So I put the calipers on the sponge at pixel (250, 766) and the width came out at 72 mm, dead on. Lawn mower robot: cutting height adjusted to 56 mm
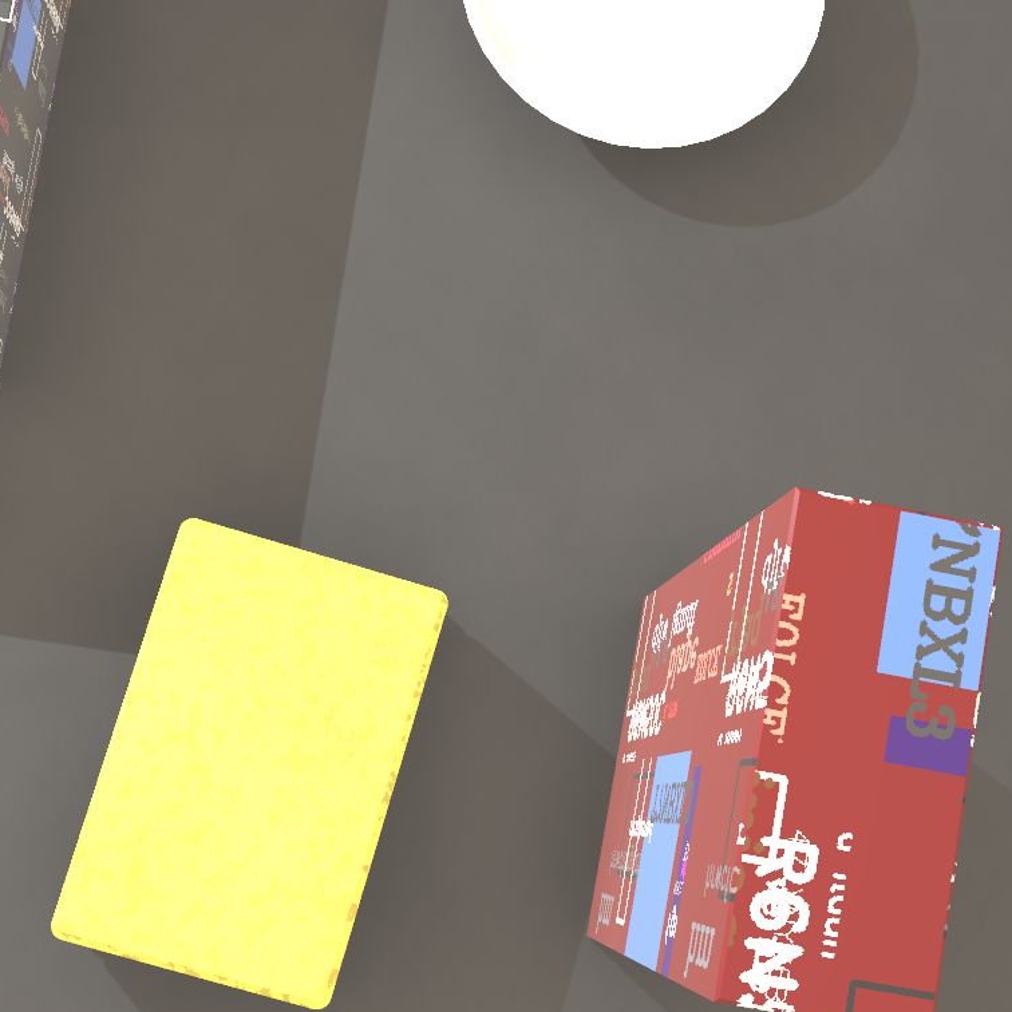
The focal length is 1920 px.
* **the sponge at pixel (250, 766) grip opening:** 72 mm
